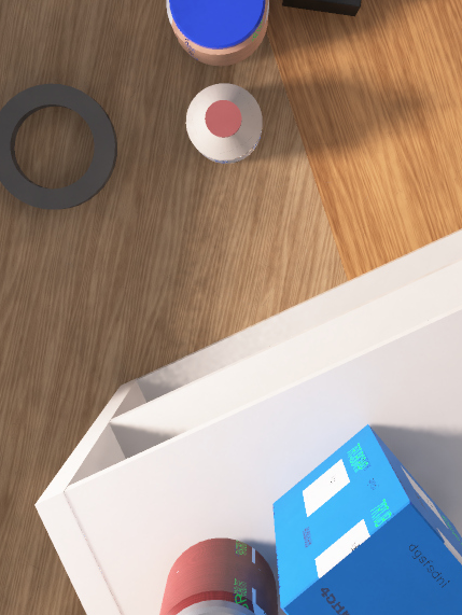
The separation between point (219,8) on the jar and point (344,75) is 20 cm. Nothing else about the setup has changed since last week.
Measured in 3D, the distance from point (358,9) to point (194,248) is 31 cm.
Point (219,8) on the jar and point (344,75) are 20 cm apart.
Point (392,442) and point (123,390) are 58 cm apart.
